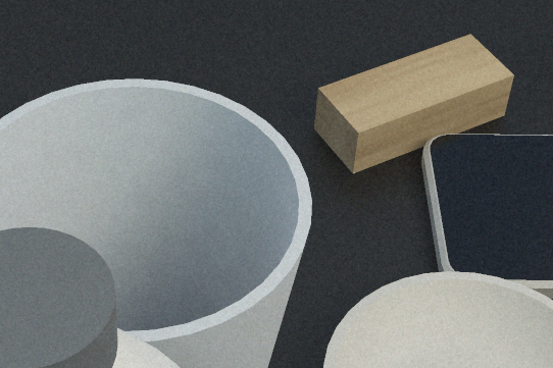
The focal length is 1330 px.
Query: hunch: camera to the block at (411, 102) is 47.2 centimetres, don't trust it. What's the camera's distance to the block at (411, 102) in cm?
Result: I'd say 45.3 centimetres.
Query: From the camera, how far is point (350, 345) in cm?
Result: I'd estimate 38.4 centimetres.
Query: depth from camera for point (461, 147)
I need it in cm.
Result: Somewhere near 45.5 centimetres.
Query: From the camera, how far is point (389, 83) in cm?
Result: I'd say 46 centimetres.
